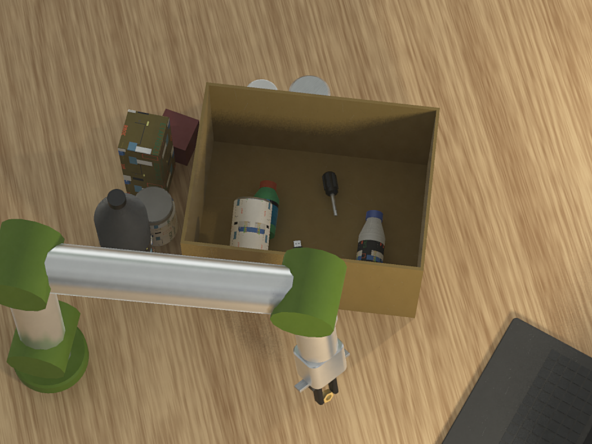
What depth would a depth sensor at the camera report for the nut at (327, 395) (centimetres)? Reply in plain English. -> Depth: 298 cm.
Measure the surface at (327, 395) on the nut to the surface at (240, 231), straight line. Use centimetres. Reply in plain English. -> Around 33 cm, point to point.
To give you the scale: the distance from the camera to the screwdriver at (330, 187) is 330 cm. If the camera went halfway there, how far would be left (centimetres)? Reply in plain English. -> That comes to 165 cm.
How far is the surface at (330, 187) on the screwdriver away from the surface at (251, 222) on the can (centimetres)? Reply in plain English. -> I get 20 cm.
